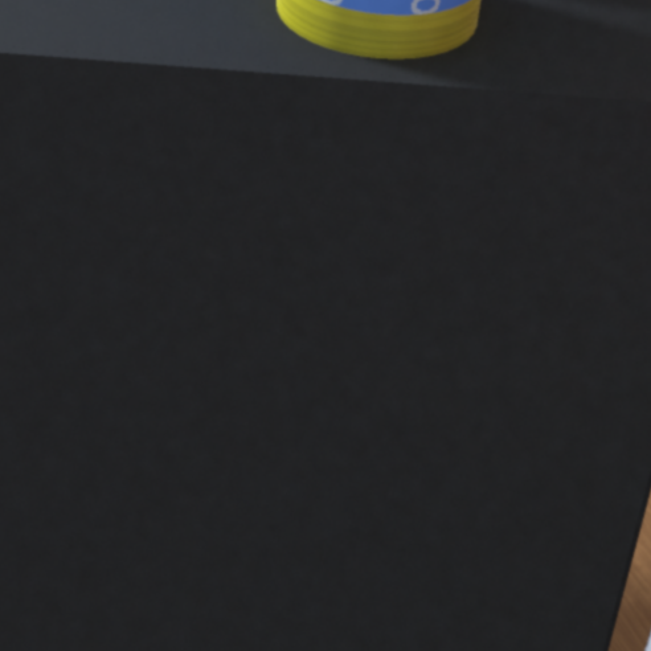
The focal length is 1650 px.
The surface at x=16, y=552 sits 613 mm from the camera.
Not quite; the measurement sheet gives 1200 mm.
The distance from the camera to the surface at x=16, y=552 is 1200 mm.
